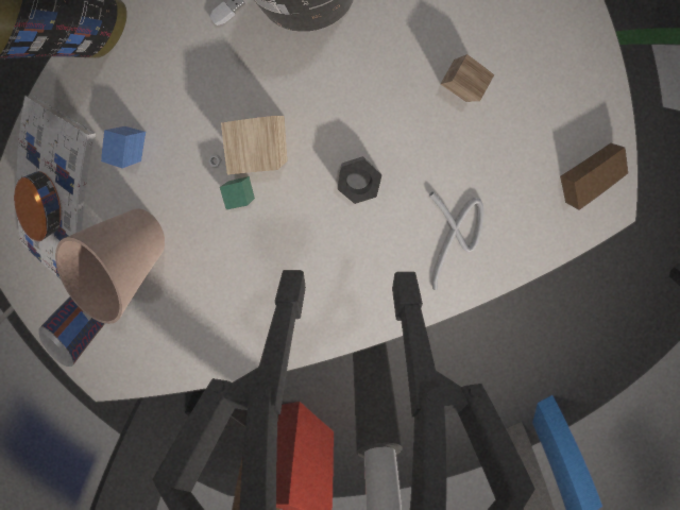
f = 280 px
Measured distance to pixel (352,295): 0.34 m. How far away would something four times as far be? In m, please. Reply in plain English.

That would be 1.36 m.

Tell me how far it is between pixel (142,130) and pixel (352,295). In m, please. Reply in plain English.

Straight-line distance, pixel (142,130) to pixel (352,295): 0.32 m.

